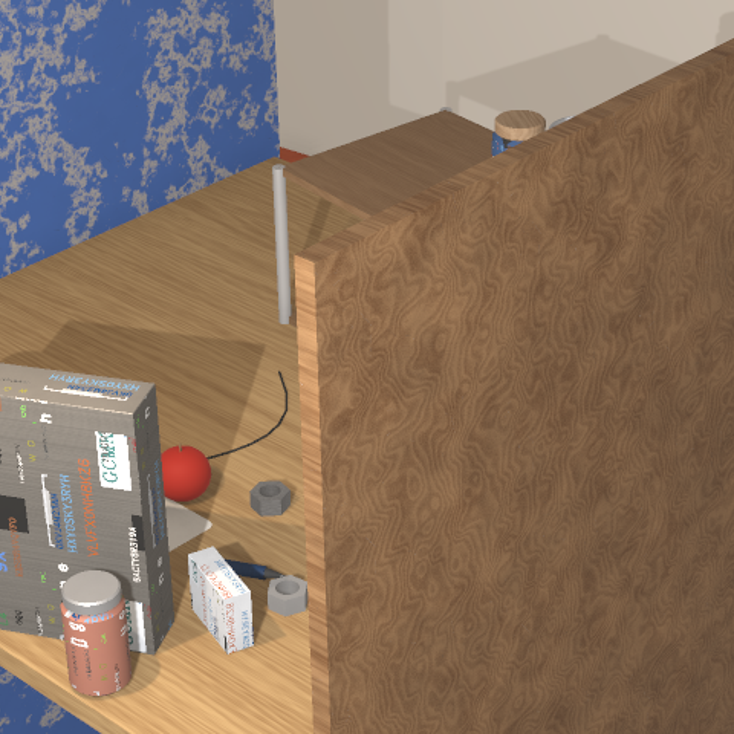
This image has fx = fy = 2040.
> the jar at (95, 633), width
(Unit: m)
0.06
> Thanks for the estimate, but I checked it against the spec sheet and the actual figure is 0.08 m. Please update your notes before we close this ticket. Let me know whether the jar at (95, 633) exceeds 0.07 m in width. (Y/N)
Y
